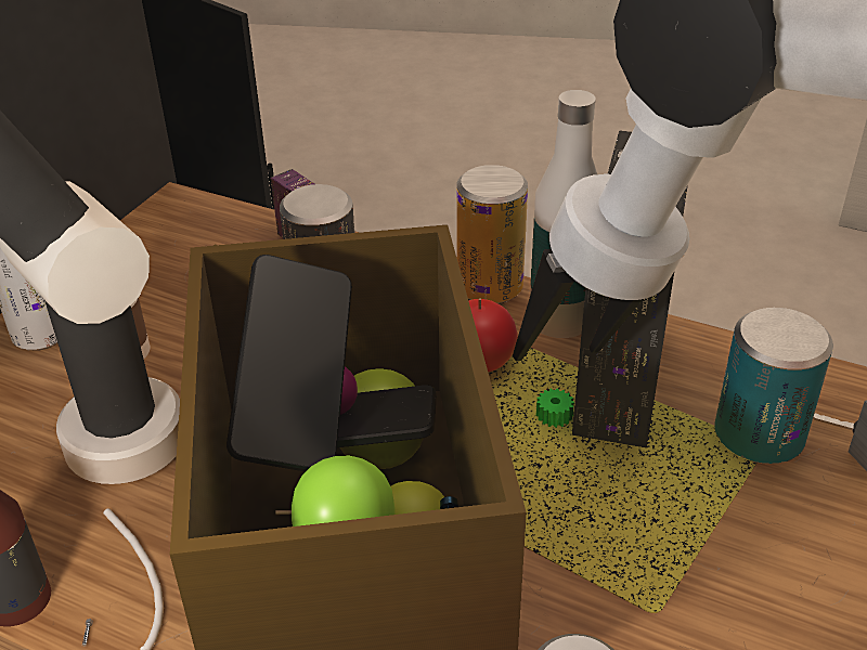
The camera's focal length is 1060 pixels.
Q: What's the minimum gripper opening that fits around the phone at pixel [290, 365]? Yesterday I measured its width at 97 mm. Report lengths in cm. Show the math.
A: True size ≈ 9.7 cm, as given
No estimate is needed, so the answer is 9.7 cm.
